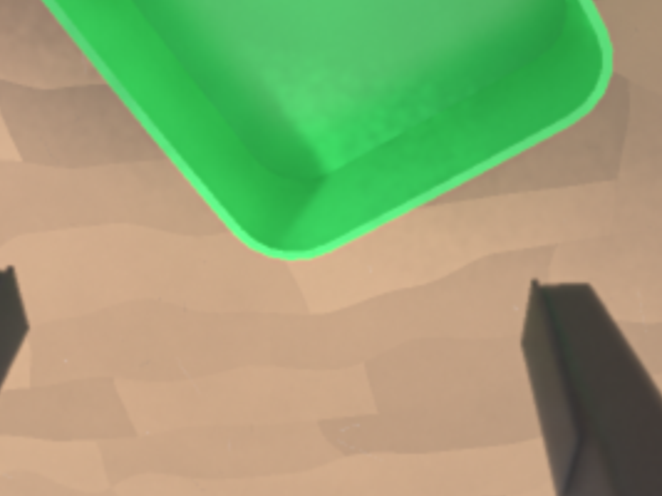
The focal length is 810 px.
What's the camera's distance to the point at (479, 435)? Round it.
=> approximately 14 inches
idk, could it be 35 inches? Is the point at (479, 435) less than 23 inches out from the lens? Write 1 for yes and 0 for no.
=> 1
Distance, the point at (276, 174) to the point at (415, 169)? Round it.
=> approximately 2 inches
